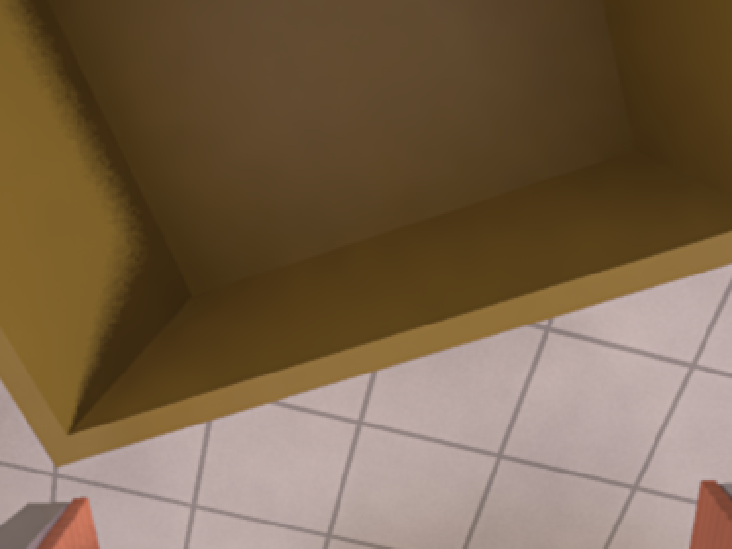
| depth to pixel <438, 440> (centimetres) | 17.3 |
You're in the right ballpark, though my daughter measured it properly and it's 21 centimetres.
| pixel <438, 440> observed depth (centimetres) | 21 |
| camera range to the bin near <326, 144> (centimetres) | 17.8 |
